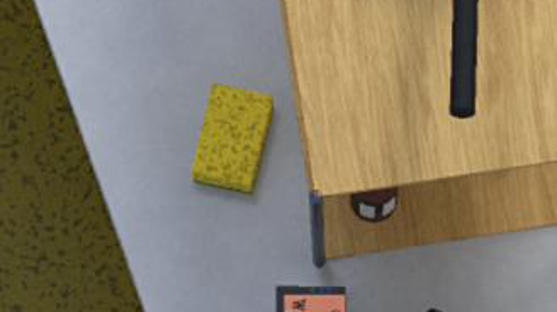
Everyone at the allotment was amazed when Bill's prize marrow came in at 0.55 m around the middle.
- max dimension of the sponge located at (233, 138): 0.1 m
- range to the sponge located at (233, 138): 3.18 m
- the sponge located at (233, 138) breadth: 0.06 m
